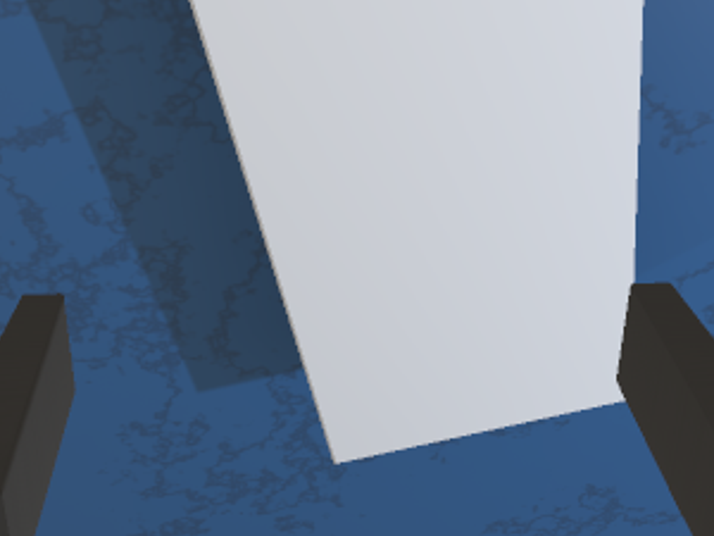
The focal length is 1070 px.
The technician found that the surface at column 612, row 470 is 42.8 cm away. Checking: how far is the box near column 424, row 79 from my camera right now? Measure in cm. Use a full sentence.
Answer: The camera sees the box near column 424, row 79 at a depth of 22.6 cm.
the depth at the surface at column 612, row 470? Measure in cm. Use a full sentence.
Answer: The distance between the lens and the surface at column 612, row 470 is 42.8 cm.
